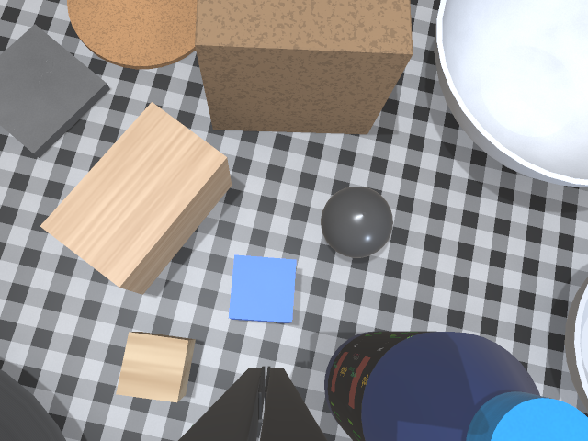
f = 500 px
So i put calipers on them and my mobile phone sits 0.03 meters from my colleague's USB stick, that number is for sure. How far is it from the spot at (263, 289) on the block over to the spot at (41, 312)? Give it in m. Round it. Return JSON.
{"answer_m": 0.13}

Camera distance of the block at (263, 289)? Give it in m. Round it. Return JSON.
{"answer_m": 0.26}

